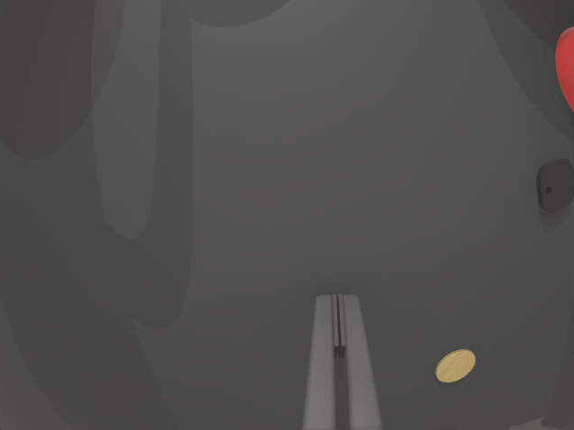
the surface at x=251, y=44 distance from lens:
94 mm
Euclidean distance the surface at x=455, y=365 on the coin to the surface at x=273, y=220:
115 mm
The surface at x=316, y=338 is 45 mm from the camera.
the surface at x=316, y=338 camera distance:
45 mm
